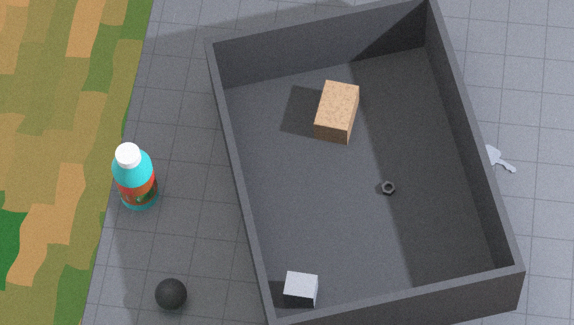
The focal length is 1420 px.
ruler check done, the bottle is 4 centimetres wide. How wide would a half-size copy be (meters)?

0.02

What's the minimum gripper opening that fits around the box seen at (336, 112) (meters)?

0.04

